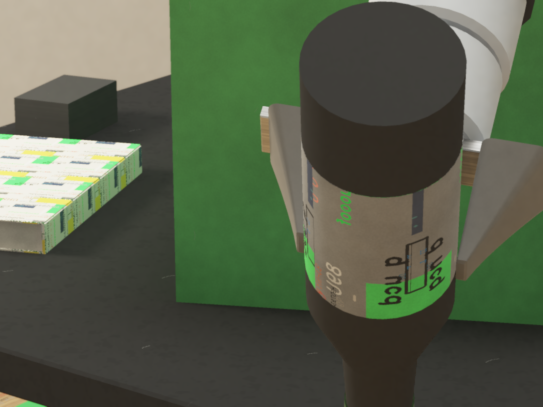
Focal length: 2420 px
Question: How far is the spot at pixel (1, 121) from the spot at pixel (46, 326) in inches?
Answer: Around 123.7 inches.

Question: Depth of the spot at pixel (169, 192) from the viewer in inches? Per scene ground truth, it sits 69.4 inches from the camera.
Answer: It's 69.4 inches, as stated.

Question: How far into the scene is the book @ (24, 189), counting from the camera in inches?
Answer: The depth is 66.9 inches.

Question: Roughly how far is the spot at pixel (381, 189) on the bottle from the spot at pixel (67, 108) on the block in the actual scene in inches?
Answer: It comes to 40.1 inches.

